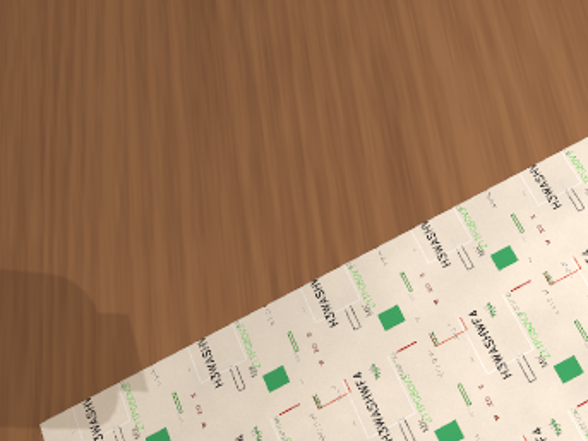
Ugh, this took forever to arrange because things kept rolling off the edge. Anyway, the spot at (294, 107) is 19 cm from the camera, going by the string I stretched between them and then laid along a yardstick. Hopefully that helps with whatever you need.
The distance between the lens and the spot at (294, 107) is 19 cm.
